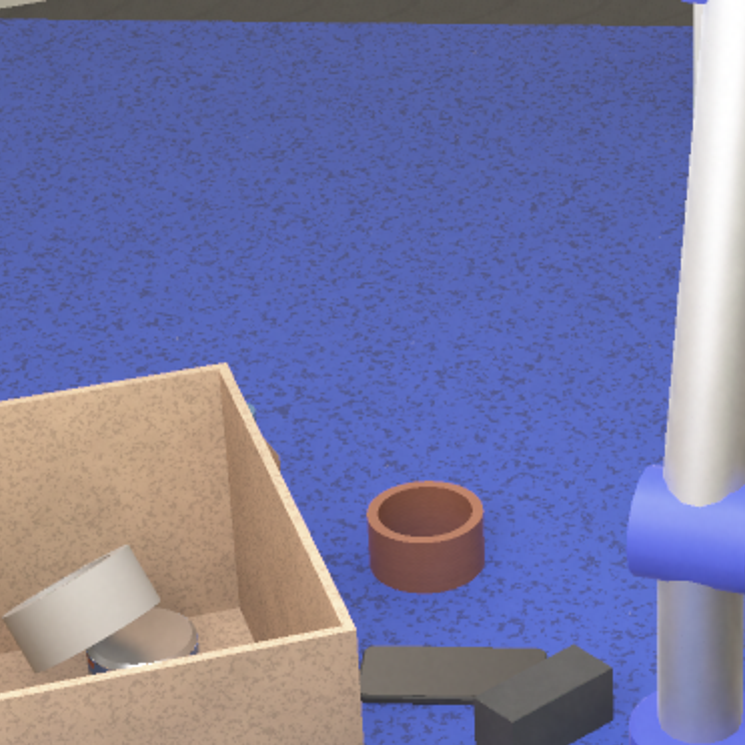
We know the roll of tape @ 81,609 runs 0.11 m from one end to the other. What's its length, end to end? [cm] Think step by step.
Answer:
Actual span = 11.0 cm (given)
There's nothing to calculate: the length is 11.0 cm.
